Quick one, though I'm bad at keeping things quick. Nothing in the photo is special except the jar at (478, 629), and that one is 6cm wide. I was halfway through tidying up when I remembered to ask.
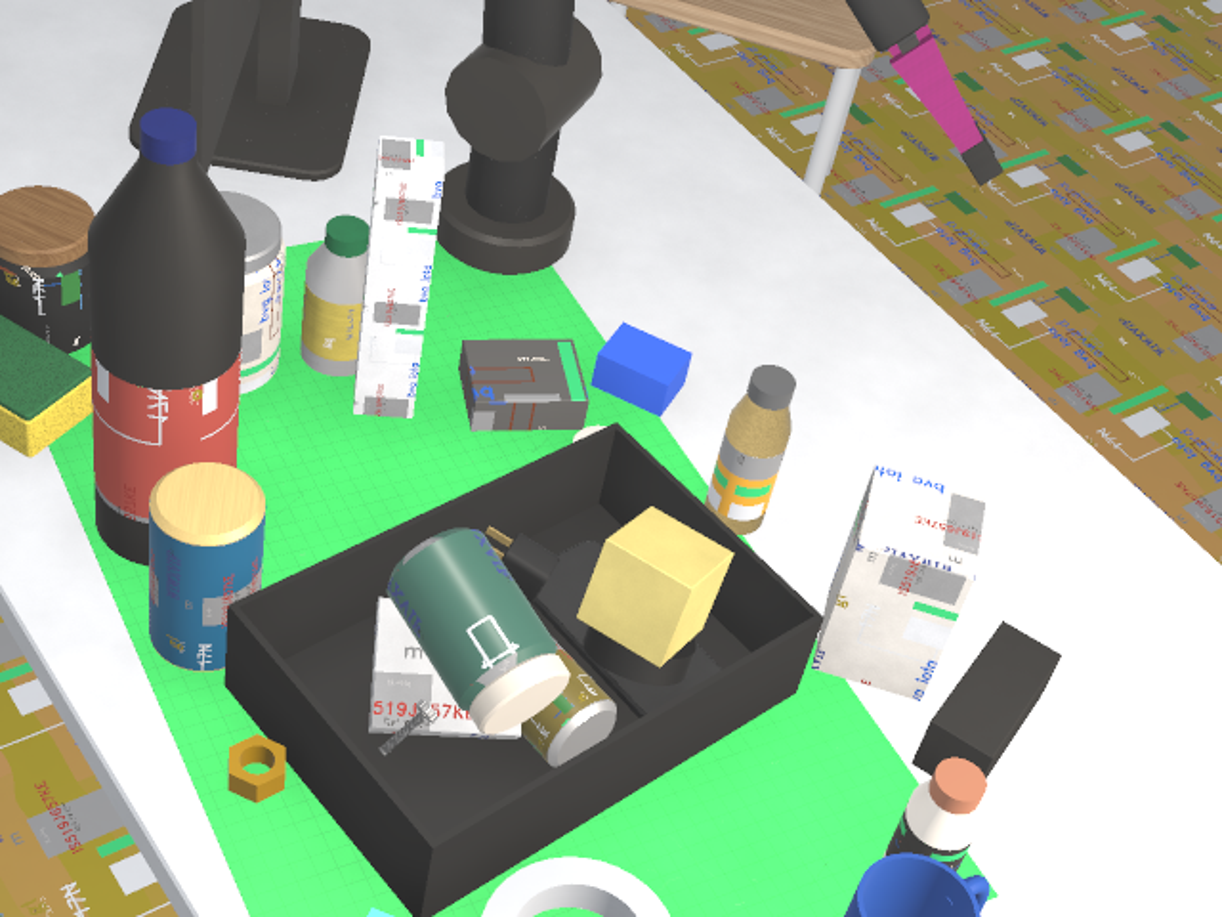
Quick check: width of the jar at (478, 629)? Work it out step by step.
Real size ≈ 6.0 cm (given)
No estimate is needed, so the answer is 6.0 cm.
